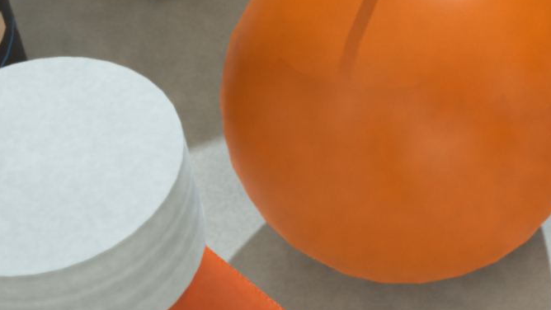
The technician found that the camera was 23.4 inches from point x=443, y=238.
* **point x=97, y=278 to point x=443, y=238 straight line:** 9.7 inches.
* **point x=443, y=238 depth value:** 23.4 inches.
